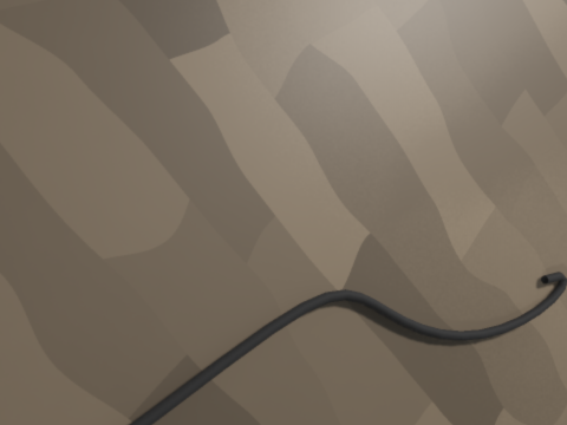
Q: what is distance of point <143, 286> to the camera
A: about 19.5 cm
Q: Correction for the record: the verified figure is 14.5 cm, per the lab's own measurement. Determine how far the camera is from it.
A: 14.5 cm
